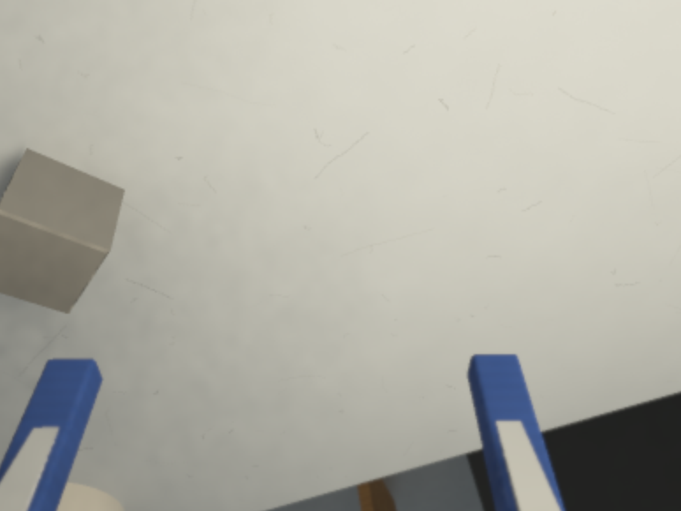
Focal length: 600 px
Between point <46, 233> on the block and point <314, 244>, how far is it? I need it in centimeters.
10.6
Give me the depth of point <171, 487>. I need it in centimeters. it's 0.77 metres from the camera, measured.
77
